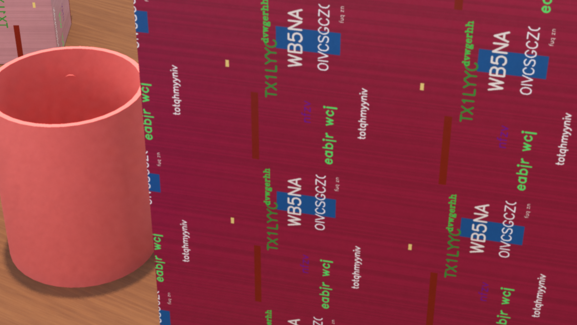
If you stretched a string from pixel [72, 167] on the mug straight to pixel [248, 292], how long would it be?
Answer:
15.3 centimetres.
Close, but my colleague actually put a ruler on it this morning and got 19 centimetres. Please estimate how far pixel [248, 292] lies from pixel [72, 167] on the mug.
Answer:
19 centimetres.
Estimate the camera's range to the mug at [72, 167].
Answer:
78.8 centimetres.
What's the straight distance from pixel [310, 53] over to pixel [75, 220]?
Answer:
30.8 centimetres.
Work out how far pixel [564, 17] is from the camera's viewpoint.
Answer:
52.5 centimetres.
